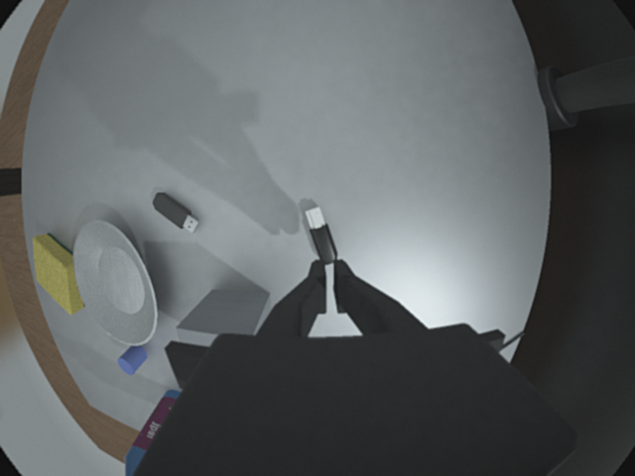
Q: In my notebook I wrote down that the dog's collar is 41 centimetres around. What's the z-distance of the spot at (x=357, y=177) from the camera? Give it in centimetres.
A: 18.9 centimeters
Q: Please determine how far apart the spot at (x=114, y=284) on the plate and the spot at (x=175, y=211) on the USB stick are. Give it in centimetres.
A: 13.8 centimeters
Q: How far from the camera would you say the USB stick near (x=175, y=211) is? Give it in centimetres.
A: 18.1 centimeters
